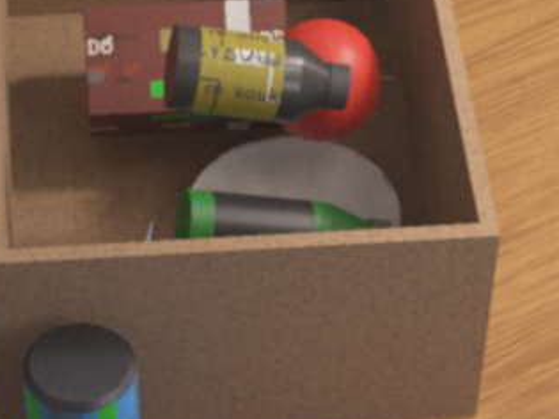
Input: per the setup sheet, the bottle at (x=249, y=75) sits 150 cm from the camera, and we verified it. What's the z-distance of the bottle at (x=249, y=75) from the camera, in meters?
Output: 1.5 m.
